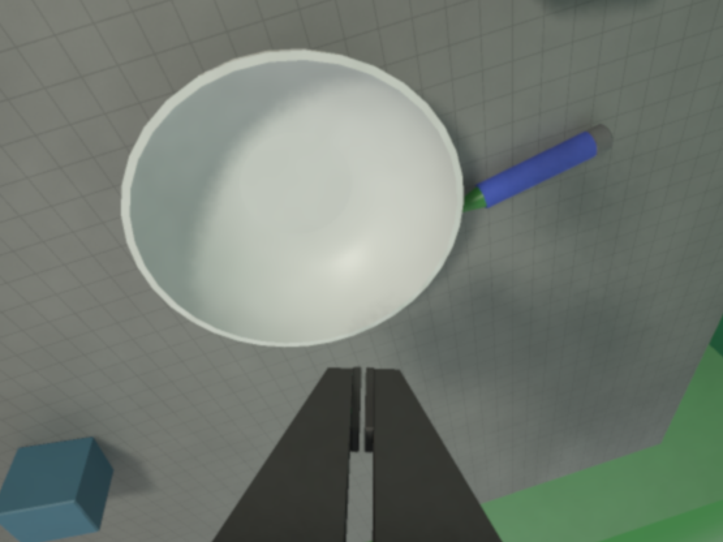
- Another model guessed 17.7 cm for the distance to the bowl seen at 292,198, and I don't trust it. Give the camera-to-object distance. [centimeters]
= 23.7
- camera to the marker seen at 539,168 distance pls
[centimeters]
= 24.6
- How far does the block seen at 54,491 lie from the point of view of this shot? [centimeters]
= 29.3
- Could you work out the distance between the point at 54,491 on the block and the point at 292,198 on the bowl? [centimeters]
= 26
